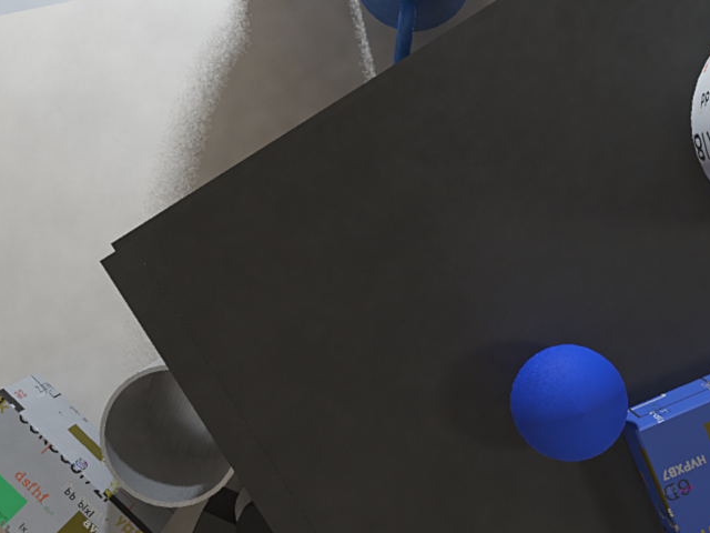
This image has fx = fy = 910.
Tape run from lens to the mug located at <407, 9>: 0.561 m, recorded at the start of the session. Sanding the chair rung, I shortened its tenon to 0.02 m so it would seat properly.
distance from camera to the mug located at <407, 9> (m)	0.561
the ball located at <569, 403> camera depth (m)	0.322
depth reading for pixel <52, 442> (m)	0.599
